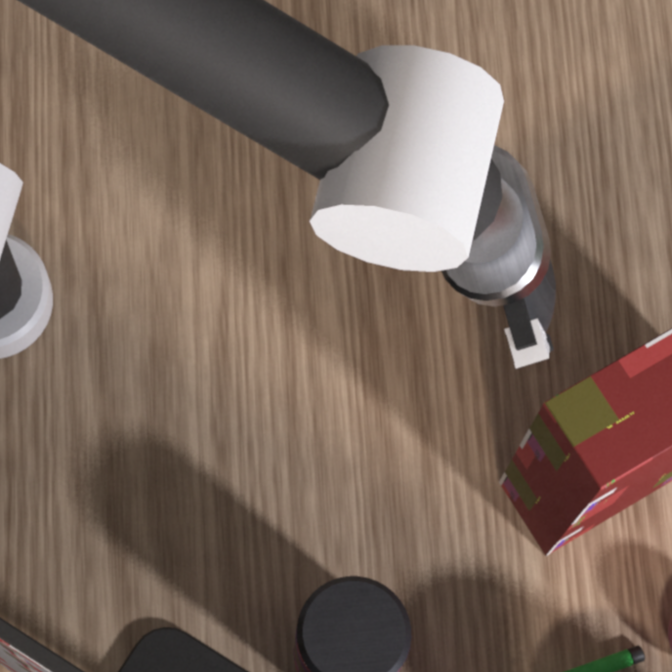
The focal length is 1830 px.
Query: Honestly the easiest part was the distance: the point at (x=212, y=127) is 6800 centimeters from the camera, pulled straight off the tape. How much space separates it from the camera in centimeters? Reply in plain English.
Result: It looks closer to 139.1 centimeters, so I'd double-check that 6800 centimeters.
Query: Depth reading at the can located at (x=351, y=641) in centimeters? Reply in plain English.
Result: That's 117 centimeters.
